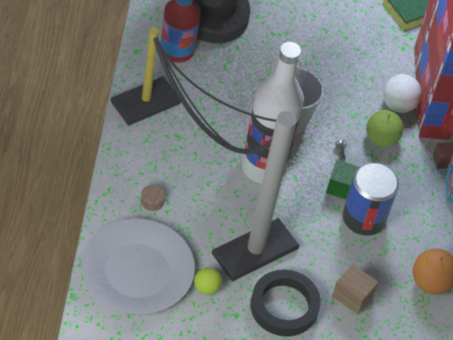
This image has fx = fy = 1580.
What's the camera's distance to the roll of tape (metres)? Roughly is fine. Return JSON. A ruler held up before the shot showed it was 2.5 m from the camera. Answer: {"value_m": 2.5}
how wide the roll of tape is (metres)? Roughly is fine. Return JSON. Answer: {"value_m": 0.1}
